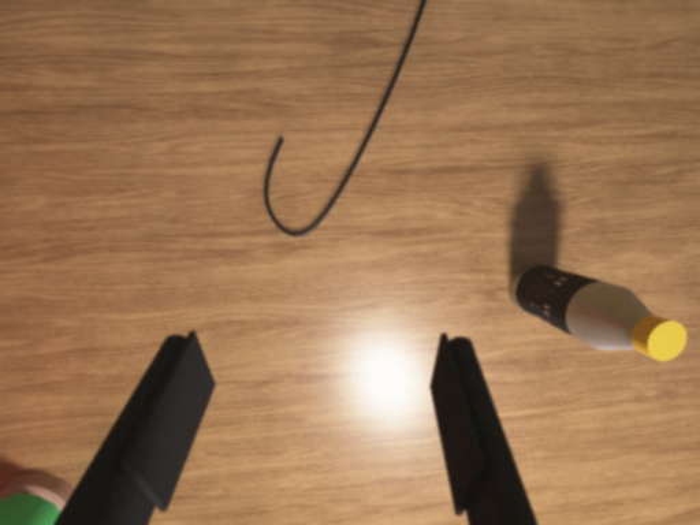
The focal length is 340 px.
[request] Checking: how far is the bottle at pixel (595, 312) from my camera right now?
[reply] Approximately 27.7cm.
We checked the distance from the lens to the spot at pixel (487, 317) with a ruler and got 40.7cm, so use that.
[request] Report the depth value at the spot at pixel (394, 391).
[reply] Approximately 41.3cm.
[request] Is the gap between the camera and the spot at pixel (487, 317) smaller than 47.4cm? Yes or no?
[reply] Yes.
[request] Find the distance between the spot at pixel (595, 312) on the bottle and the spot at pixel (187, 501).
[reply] Approximately 49.2cm.
